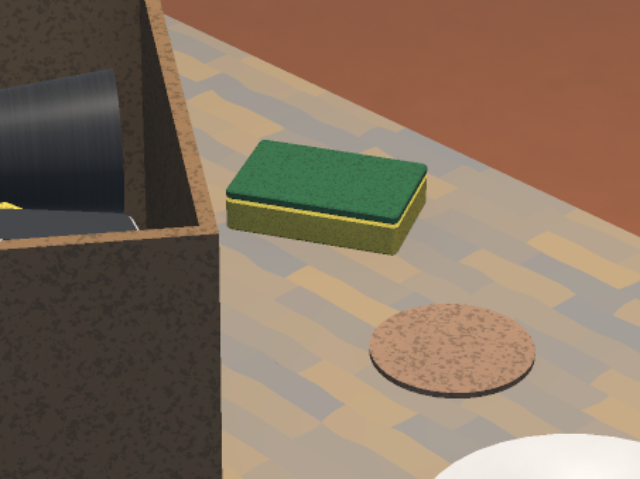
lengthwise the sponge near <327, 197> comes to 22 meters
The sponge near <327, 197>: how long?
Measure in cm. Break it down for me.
22 meters can't be right, so I'll go by the picture.
Depth ≈ 159.0 cm
Edges: (230, 182), (420, 211)
Size in the image = √((420 - 230)² + (211 - 182)²) = 192 px
Focal length ≈ 2510 px
Actual size = depth · size in the image / focal length = 159.0 · 192 / 2510 = 12.2 cm
